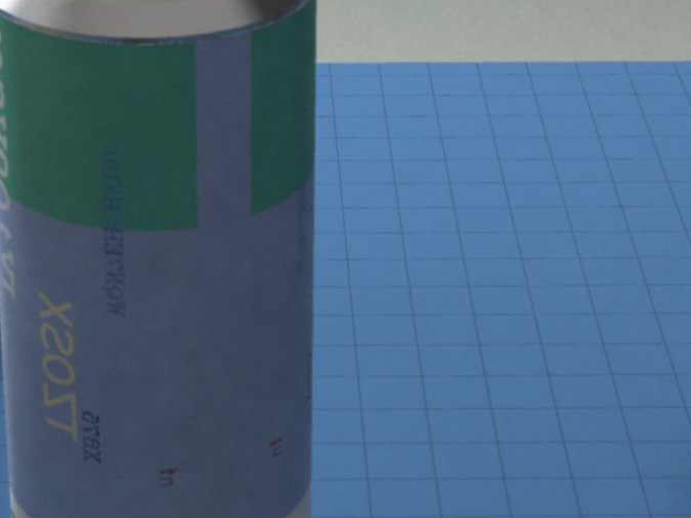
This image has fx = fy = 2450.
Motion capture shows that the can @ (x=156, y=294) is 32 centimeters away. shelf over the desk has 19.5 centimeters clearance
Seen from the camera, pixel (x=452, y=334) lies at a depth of 46 centimeters.
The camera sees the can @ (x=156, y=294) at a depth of 32 centimeters.
